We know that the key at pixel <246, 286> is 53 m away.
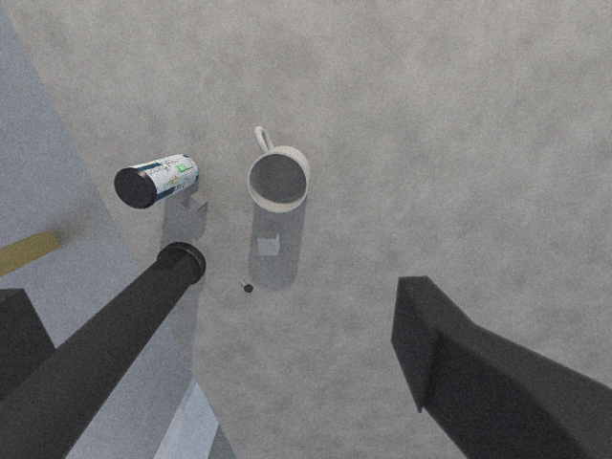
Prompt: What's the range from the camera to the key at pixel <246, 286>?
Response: It looks closer to 53 centimeters, so I'd double-check that 53 m.

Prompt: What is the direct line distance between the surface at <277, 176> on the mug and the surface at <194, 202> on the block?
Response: ~14.6 centimeters.

